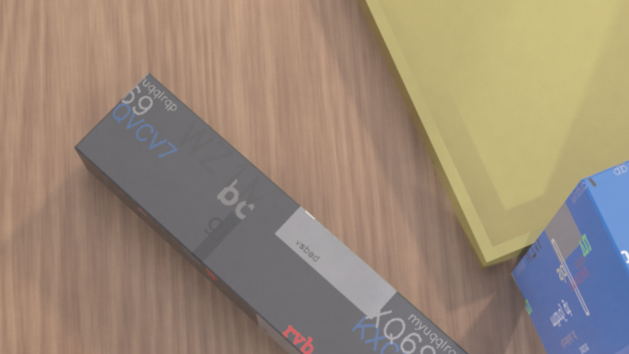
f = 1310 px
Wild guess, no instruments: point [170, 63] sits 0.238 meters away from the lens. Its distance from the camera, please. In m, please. 0.63 meters
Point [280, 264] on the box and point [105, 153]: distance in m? 0.092 meters
